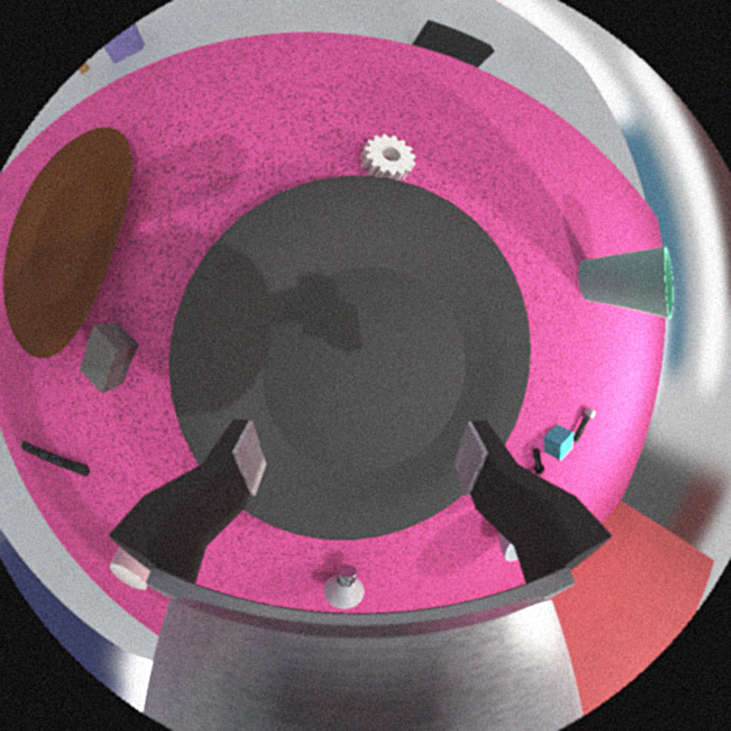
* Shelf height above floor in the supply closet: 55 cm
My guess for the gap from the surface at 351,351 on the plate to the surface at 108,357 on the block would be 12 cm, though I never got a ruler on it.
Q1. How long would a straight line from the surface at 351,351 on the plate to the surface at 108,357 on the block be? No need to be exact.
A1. Approximately 15 cm.

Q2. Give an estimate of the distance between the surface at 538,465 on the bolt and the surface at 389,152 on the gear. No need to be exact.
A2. Approximately 32 cm.

